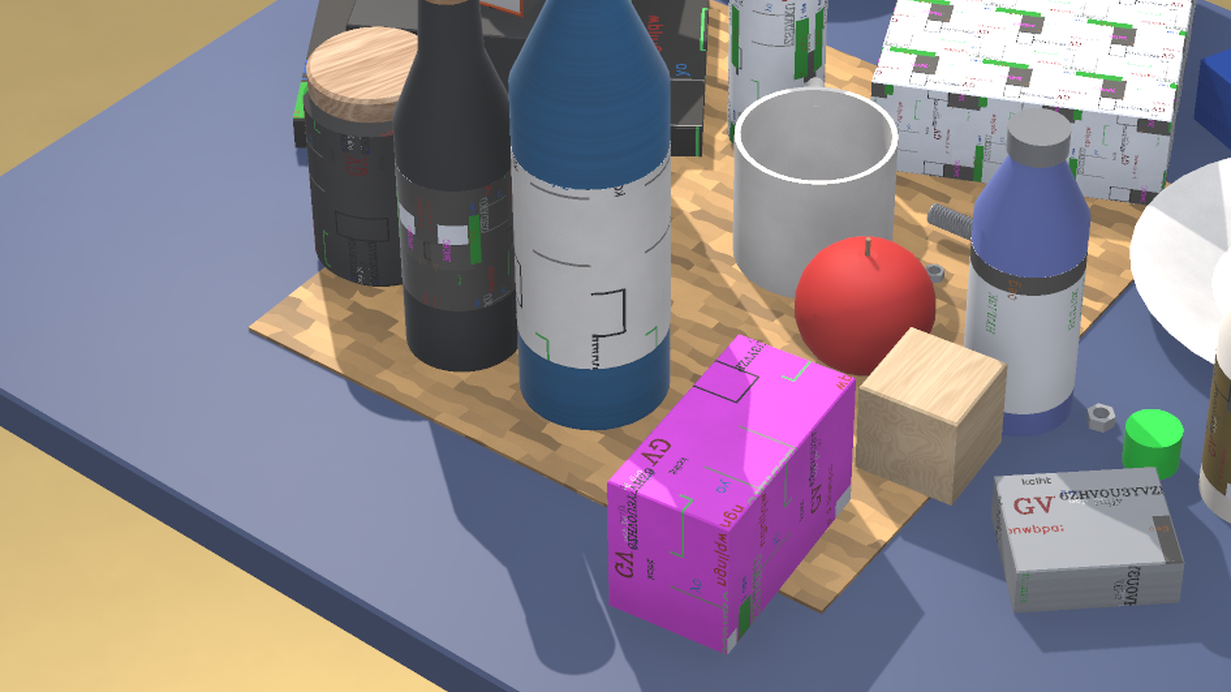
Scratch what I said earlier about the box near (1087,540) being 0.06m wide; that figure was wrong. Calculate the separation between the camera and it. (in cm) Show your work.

True size ≈ 8.3 cm
Edges: (998, 545), (1175, 534)
Apparent size = √((1175 - 998)² + (545 - 534)²) = 177 px
Focal length ≈ 3180 px
Depth = focal length × true size / apparent size = 3180 × 8.3 / 177 = 149.1 cm
